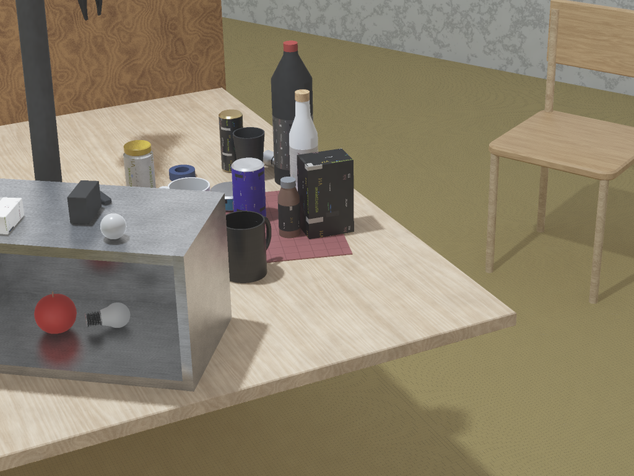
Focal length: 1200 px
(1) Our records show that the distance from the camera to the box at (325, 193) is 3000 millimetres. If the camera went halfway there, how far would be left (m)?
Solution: 1.5
